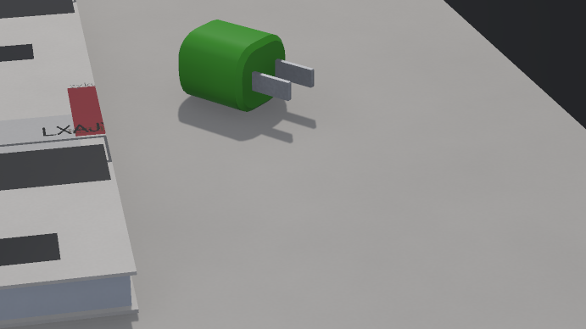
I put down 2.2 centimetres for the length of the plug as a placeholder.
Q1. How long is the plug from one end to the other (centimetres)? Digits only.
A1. 4.5

